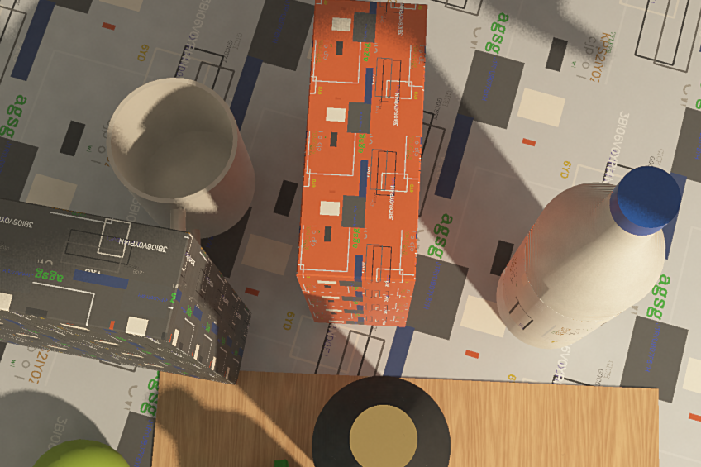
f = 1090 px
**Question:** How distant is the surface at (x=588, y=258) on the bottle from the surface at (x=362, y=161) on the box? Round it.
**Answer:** 14 centimetres

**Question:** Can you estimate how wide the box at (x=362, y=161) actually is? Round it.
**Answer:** 7 centimetres

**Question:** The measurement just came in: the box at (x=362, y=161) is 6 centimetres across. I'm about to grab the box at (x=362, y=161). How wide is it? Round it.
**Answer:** 6 centimetres

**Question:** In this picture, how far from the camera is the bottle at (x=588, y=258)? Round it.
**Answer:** 53 centimetres

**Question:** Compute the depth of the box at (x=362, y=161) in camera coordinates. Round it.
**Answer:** 57 centimetres

